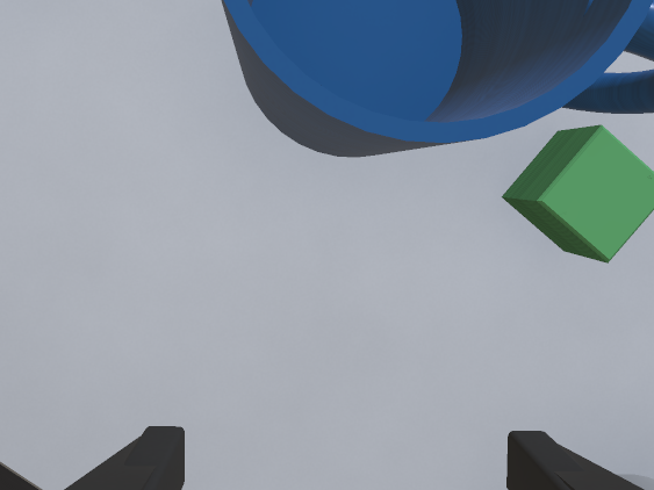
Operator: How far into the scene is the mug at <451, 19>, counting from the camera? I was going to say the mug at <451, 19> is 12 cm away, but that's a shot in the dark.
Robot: 17.6 cm
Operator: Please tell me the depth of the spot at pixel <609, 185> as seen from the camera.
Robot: 16.3 cm
